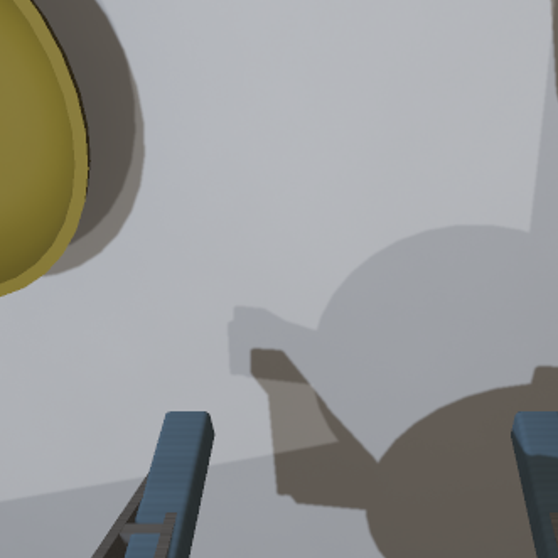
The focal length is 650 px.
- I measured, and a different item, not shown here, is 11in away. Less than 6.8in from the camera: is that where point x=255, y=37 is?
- yes
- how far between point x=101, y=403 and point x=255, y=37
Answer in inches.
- roughly 4.6in
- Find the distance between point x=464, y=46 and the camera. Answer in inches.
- roughly 5.2in
